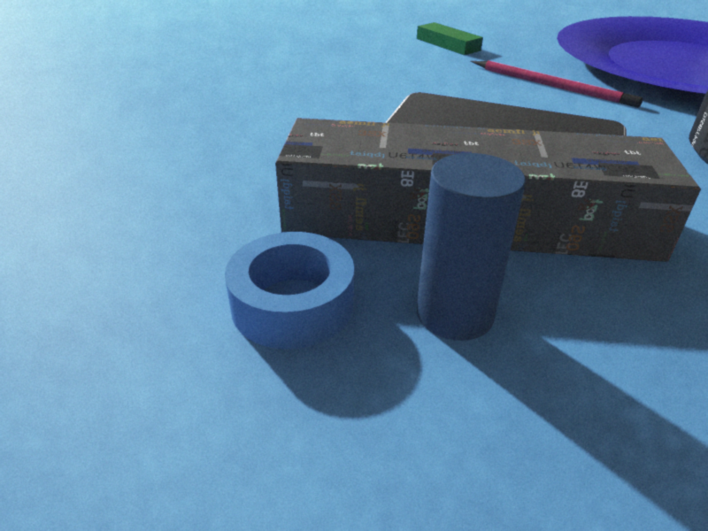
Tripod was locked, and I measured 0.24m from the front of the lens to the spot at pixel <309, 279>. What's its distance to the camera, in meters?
I'll go with the given 0.24m.
